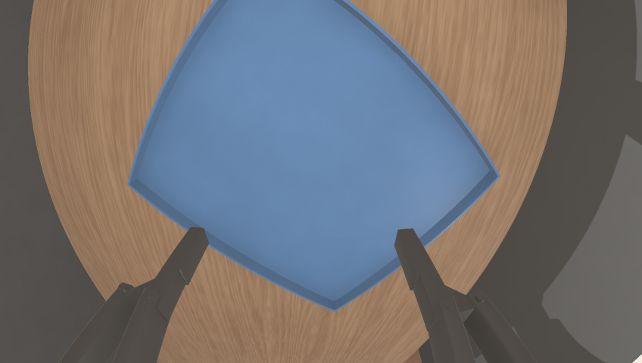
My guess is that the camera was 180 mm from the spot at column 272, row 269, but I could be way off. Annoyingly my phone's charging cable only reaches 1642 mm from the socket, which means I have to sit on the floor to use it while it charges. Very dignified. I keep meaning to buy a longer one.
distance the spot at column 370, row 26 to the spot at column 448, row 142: 104 mm
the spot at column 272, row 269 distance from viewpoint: 221 mm
